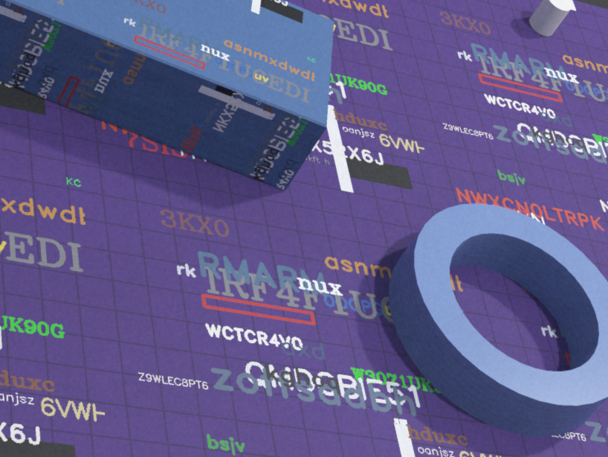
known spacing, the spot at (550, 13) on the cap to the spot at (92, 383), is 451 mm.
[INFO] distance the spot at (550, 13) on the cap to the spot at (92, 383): 451 mm.
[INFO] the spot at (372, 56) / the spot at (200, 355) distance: 271 mm.
